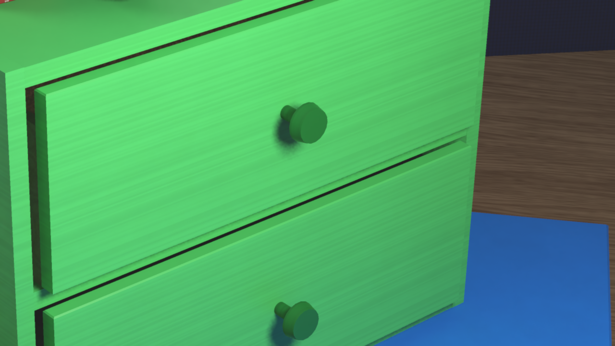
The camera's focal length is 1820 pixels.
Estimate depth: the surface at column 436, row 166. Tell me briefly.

Roughly 134.7 cm.

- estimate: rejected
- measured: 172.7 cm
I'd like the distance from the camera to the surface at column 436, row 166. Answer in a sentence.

I'll go with the given 172.7 cm.

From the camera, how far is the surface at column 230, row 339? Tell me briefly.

161.4 cm from the camera.

